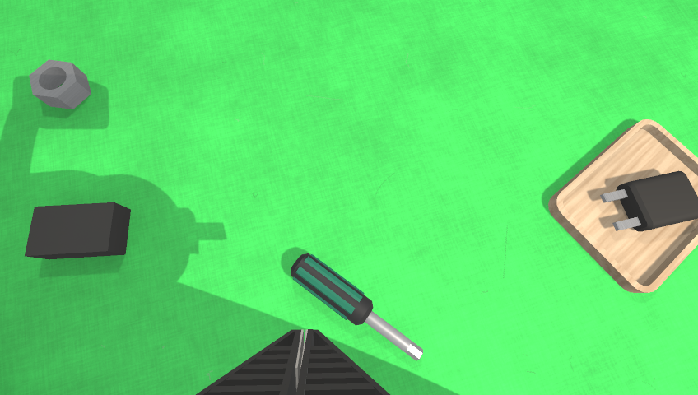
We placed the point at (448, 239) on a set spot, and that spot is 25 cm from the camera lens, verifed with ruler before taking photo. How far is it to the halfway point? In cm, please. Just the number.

12.5

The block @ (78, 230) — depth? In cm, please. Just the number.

22.4

